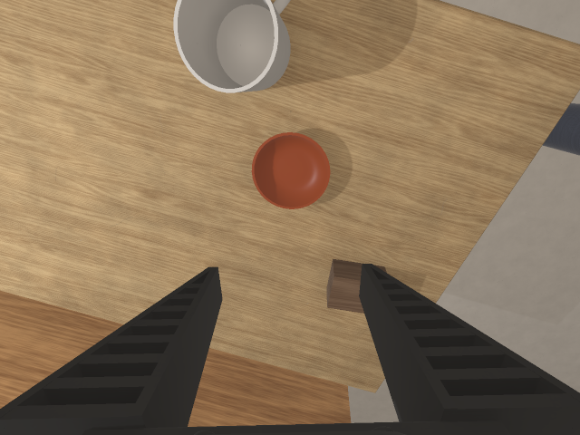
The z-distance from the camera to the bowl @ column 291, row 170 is 0.341 meters.
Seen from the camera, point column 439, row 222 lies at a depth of 0.355 meters.
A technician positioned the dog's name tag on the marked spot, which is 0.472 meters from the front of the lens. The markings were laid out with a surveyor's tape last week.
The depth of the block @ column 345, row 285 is 0.361 meters.
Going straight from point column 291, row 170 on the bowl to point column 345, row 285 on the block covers 0.164 meters.
